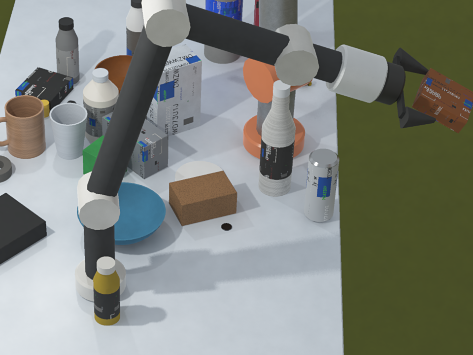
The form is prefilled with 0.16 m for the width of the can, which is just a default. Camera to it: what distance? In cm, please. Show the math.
Real span ≈ 5.3 cm
Endpoints: (306, 183), (336, 187)
Apparent span = √((336 − 306)² + (187 − 183)²) = 30 px
Focal length ≈ 1440 px
Distance from the camera = focal length × real span / apparent span = 1440 × 5.3 / 30 = 254.4 cm
